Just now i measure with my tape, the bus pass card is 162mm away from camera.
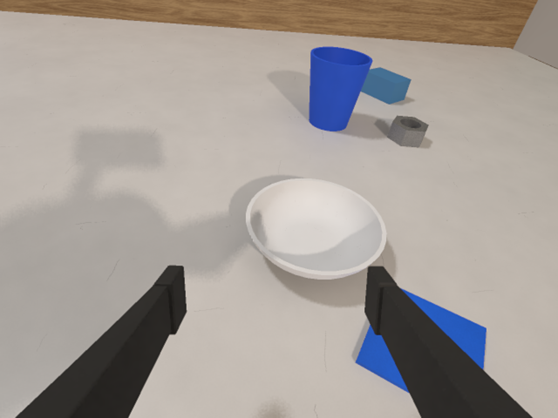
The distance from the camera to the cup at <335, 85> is 357mm.
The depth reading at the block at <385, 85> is 476mm.
